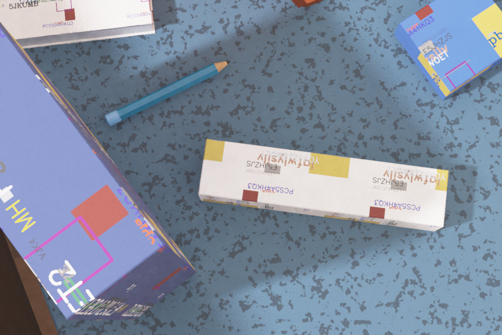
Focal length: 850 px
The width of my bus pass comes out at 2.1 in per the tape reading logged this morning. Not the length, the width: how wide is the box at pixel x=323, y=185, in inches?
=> 1.9
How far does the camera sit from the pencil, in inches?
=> 27.7
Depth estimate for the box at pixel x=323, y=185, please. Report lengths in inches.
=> 26.1
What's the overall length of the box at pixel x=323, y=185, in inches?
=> 7.6
